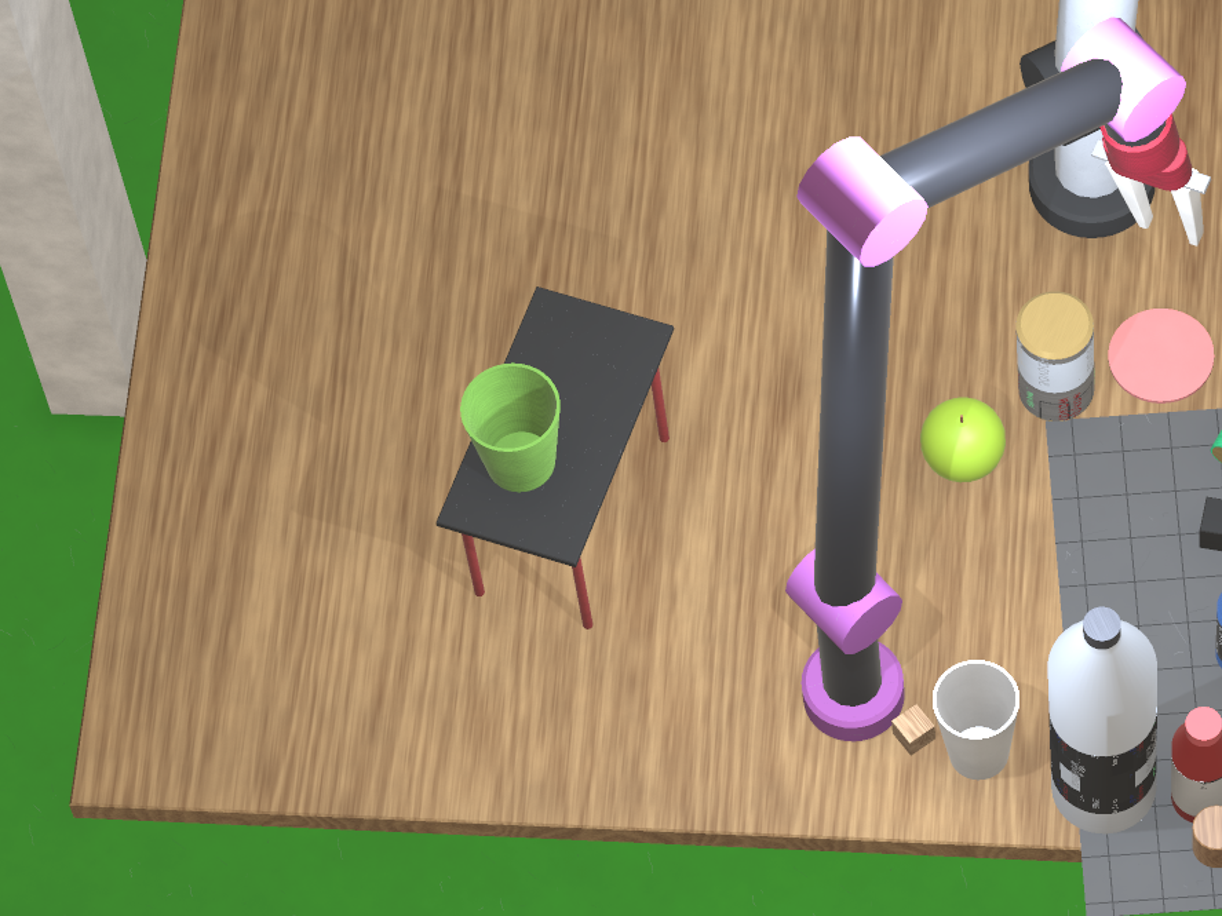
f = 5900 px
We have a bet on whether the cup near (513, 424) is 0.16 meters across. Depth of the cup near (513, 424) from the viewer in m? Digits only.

4.92

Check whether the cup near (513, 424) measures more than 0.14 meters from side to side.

no

